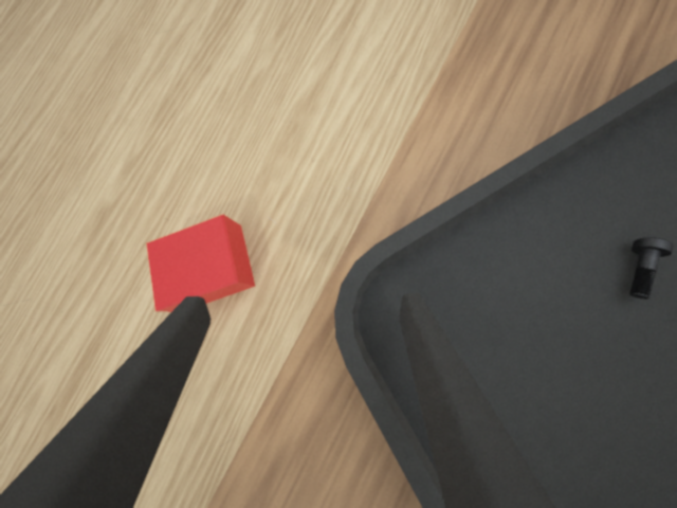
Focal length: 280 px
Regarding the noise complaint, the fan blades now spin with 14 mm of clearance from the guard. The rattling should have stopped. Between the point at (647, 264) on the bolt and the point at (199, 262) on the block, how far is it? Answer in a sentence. The 3D distance between the point at (199, 262) on the block and the point at (647, 264) on the bolt comes to 195 mm.
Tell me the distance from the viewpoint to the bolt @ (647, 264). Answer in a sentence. The camera sees the bolt @ (647, 264) at a depth of 113 mm.
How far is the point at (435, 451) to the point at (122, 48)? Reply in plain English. Straight-line distance, the point at (435, 451) to the point at (122, 48): 310 mm.
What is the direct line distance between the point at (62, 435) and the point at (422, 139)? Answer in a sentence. In the real scene, the point at (62, 435) and the point at (422, 139) are separated by 171 mm, point to point.
